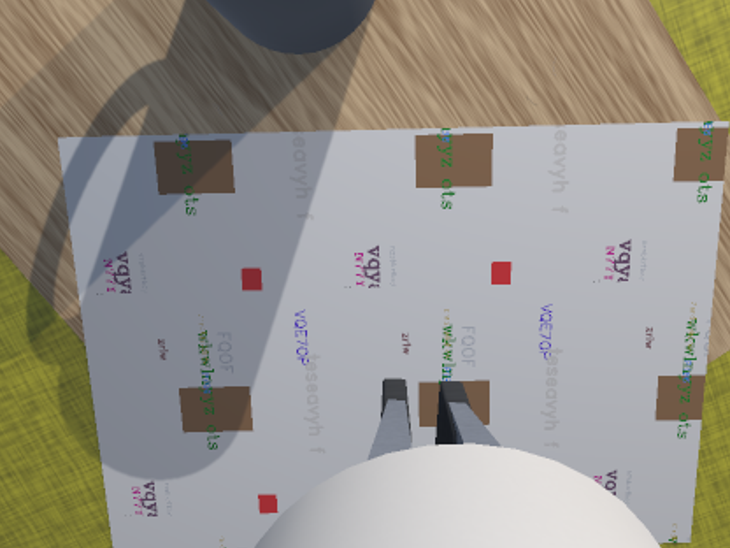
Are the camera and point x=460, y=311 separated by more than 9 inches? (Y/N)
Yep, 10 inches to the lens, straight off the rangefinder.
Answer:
Y
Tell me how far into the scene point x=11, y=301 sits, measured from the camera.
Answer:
10 inches
